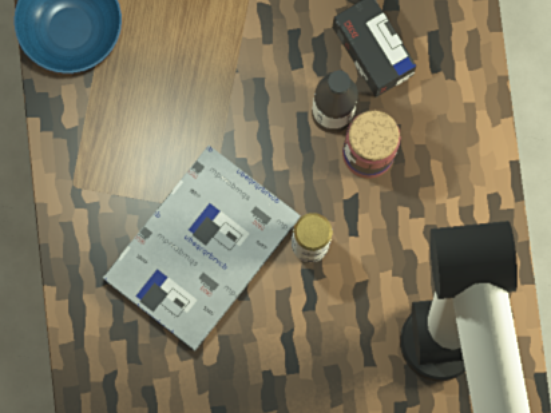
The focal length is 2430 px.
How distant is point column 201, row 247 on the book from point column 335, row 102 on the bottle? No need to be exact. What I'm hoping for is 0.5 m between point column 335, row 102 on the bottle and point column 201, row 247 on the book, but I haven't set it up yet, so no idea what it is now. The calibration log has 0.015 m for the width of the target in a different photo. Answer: They're about 0.3 m apart.
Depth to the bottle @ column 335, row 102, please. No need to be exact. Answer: Depth: 3.3 m.
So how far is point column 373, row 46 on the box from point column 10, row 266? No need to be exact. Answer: Estimated: 0.9 m.
